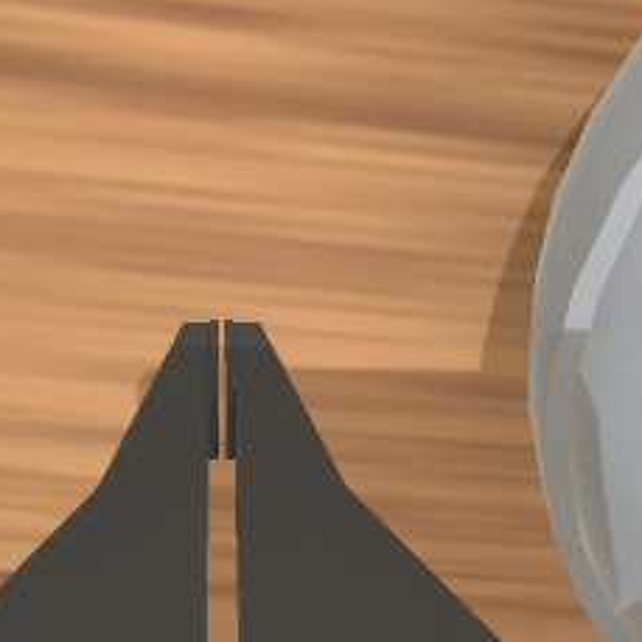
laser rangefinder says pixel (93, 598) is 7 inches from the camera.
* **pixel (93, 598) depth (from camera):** 7 inches
